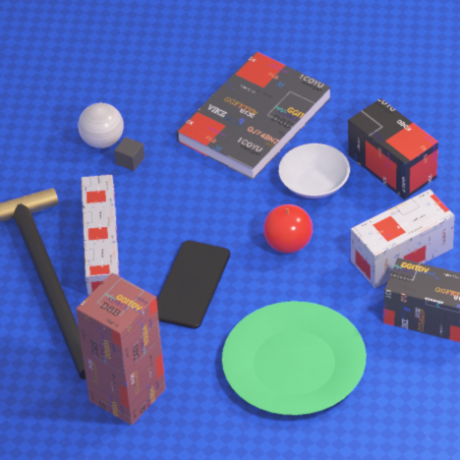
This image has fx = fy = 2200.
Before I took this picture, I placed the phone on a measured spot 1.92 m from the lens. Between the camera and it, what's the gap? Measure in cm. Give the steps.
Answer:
Depth = 192.0 cm, as given
No estimate is needed, so the answer is 192.0 cm.
